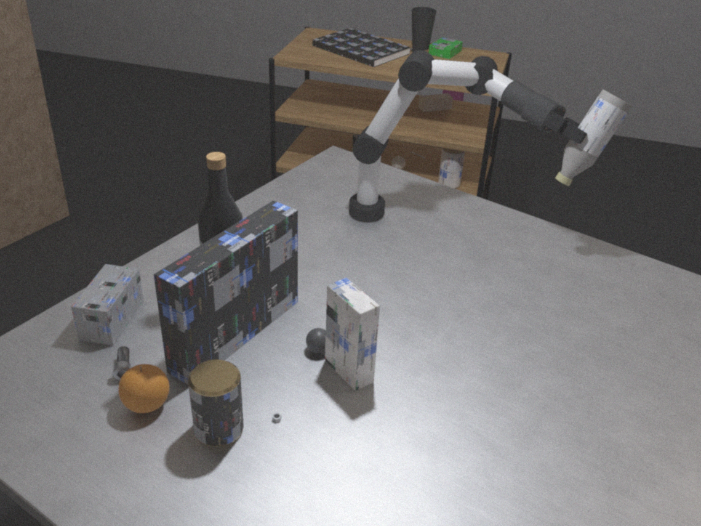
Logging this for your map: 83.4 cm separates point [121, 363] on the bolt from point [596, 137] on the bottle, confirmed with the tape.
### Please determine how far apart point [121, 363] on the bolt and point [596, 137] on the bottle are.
83.4 cm

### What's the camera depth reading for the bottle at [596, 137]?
124.4 cm

